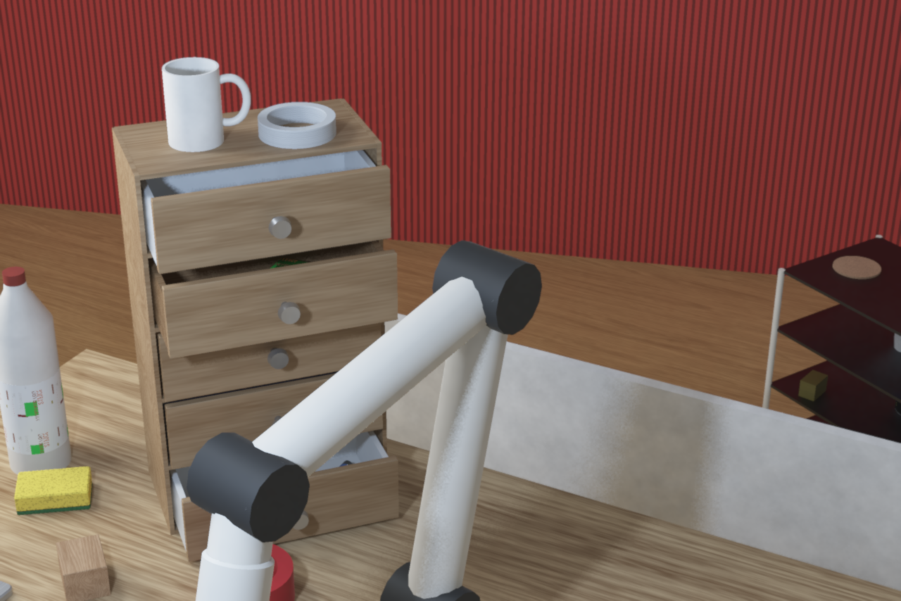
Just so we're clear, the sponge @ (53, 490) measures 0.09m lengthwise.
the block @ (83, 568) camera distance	1.69m
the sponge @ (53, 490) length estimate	0.09m
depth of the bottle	1.85m
